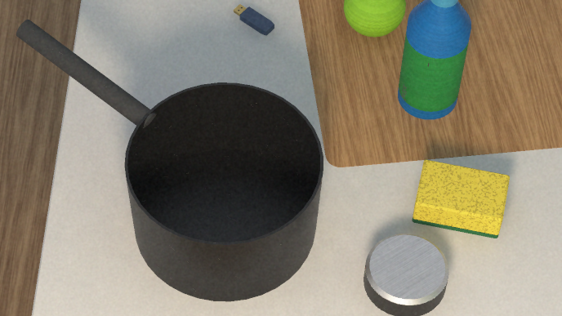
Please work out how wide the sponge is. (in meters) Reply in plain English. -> 0.09 m wide.
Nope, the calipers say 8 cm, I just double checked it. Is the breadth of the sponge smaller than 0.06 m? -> No
